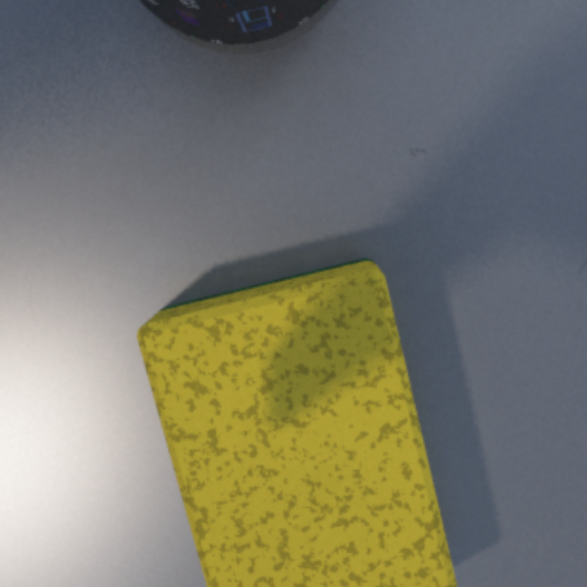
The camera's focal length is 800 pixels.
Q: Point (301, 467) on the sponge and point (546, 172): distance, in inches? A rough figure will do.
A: 4 inches.
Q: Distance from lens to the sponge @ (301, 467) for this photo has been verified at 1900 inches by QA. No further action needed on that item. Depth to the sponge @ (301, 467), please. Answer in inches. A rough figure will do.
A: That 1900 inches doesn't fit this picture. I'd estimate 7 inches.
